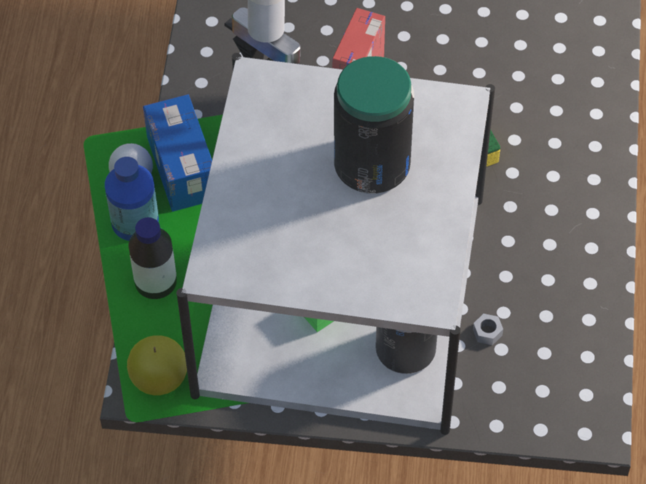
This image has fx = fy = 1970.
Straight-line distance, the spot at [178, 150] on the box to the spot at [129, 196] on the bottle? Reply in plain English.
Approximately 10 centimeters.
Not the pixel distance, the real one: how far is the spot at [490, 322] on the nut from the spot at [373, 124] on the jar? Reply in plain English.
Somewhere around 40 centimeters.
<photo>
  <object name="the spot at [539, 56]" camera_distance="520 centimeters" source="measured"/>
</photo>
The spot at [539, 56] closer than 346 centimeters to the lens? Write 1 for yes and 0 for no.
0
